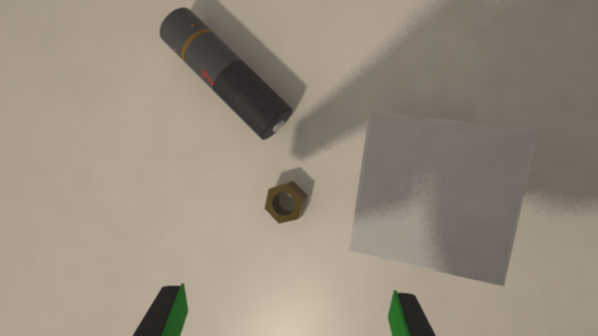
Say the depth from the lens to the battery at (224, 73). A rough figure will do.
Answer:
Approx. 15 centimeters.
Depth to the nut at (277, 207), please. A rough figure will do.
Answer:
Approx. 16 centimeters.
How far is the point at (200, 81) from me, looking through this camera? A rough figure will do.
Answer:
Approx. 17 centimeters.
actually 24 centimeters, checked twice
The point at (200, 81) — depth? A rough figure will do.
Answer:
24 centimeters.
